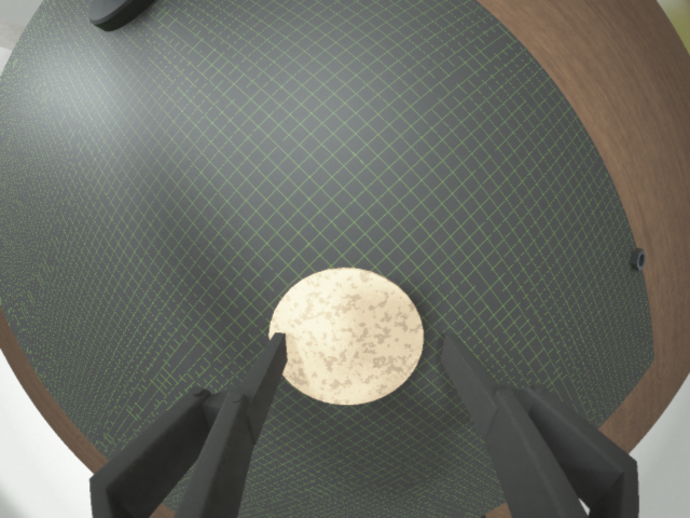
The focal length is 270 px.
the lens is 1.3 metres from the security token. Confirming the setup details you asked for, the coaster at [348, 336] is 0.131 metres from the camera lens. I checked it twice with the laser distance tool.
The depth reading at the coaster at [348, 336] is 0.131 metres.
